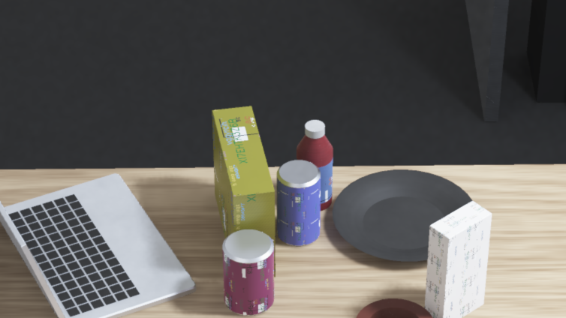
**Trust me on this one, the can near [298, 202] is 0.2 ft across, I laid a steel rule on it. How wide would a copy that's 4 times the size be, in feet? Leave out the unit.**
0.8

